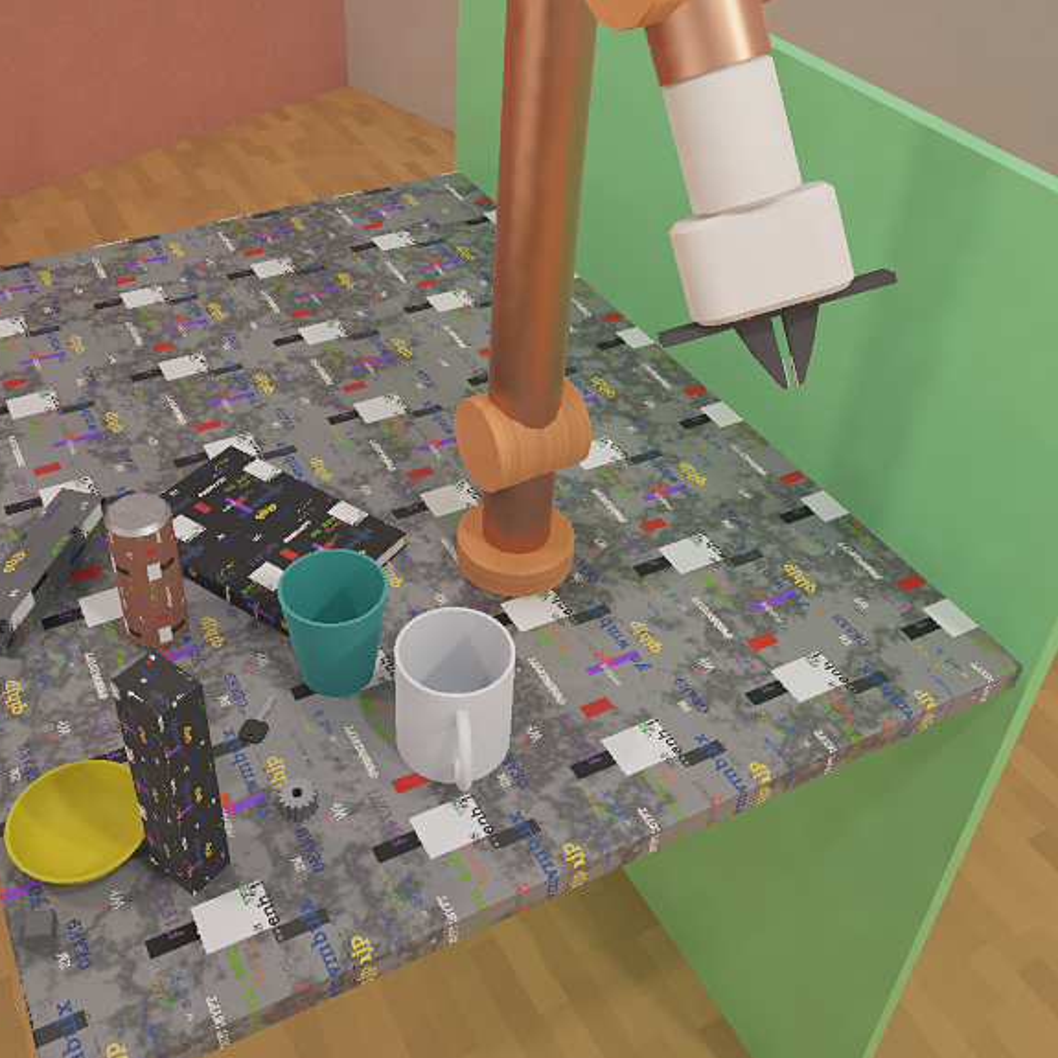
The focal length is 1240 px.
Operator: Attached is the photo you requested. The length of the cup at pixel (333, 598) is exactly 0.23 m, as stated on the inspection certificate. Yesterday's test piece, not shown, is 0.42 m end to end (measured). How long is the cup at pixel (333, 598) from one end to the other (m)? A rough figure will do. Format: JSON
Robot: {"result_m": 0.23}
